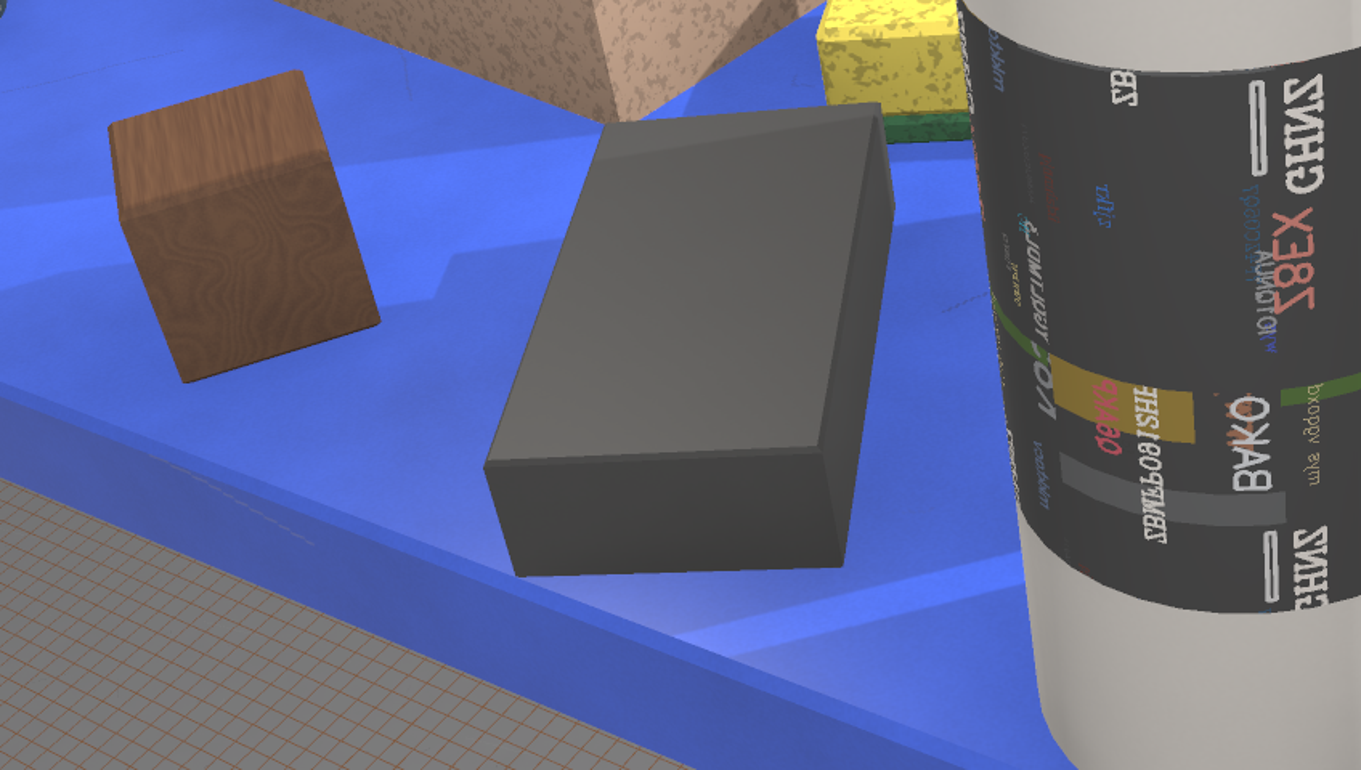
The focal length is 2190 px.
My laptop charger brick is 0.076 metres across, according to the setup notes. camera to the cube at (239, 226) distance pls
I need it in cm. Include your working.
True size ≈ 4.0 cm
Opposite edges: (134, 258), (341, 194)
Size in the image = √((341 - 134)² + (258 - 194)²) = 217 px
Distance from the camera = focal length × true size / size in the image = 2190 × 4.0 / 217 = 40.4 cm
